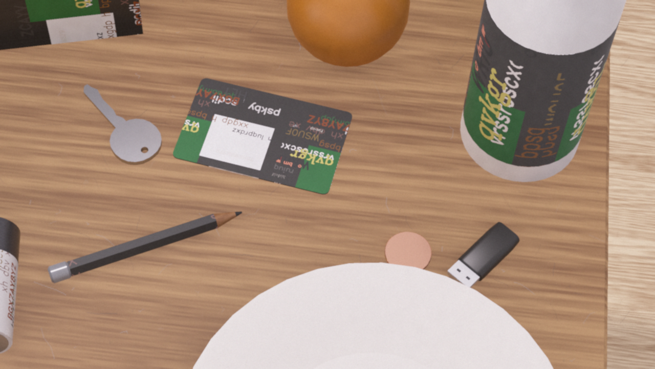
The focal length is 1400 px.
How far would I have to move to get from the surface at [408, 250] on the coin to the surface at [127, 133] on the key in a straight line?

Approx. 6.4 in.

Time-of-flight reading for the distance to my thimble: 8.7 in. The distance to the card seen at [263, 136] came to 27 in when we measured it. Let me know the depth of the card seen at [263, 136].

27 in.

